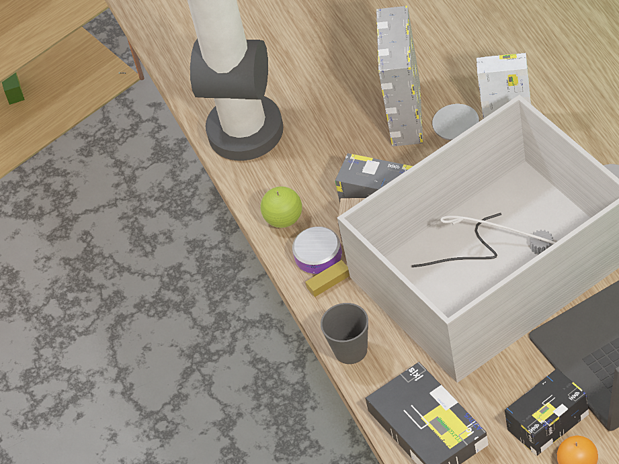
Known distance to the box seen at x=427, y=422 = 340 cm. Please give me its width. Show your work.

Depth ≈ 340.0 cm (as stated)
Opposite edges: (400, 445), (452, 397)
Apparent size = √((452 − 400)² + (445 − 397)²) = 71 px
Focal length ≈ 2220 px
Actual size = depth × apparent size / focal length = 340.0 × 71 / 2220 = 10.9 cm
